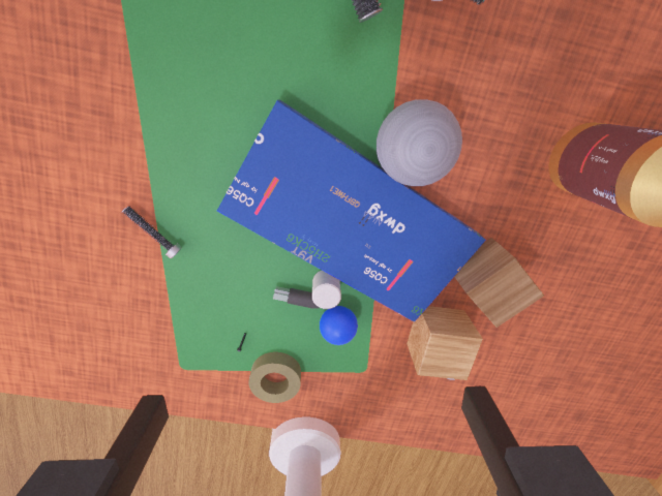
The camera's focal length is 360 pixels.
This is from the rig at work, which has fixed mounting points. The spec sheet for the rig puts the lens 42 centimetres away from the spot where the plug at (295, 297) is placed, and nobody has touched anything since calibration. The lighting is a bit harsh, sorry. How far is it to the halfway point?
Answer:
Going by the figure you gave, it's 21 centimetres.
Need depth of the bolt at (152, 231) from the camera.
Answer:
The depth is 38.8 centimetres.
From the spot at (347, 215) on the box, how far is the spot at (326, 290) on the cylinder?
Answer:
It comes to 8.5 centimetres.
